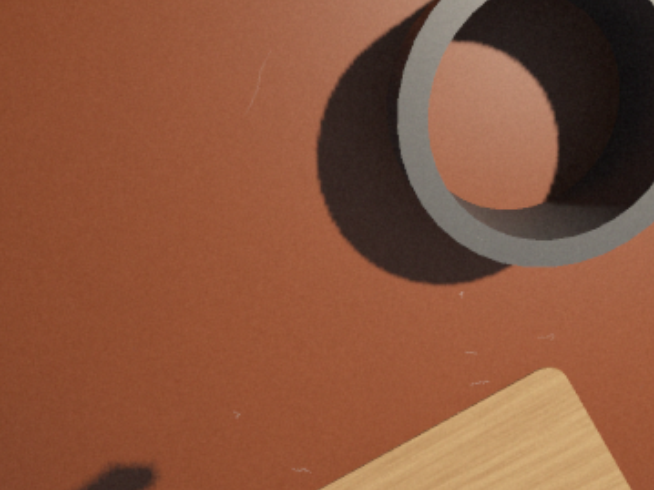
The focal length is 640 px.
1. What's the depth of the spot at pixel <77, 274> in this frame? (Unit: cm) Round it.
26 centimeters
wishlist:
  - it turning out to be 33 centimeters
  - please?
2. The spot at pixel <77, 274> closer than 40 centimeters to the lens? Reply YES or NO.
YES
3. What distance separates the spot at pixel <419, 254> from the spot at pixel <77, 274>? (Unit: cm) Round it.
14 centimeters
